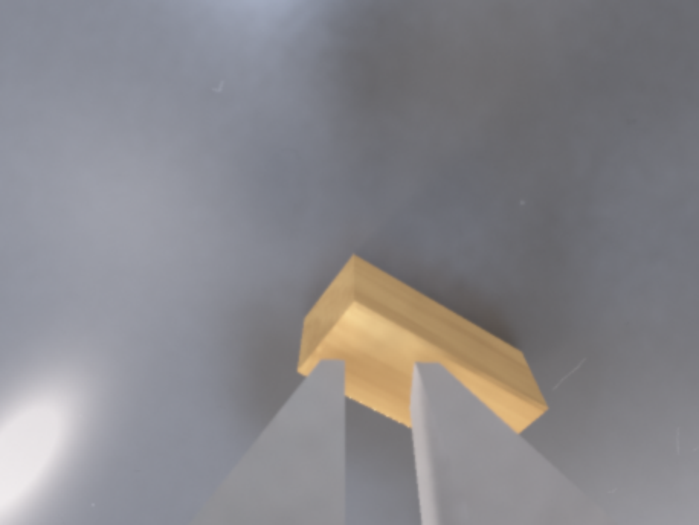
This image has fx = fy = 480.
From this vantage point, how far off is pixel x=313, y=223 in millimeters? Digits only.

139

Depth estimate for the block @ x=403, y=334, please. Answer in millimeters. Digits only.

126

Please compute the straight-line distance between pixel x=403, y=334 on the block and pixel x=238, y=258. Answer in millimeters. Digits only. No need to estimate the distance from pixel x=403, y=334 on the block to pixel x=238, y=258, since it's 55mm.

55

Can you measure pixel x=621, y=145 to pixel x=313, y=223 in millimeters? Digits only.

85

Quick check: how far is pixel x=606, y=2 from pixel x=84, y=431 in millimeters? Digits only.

216

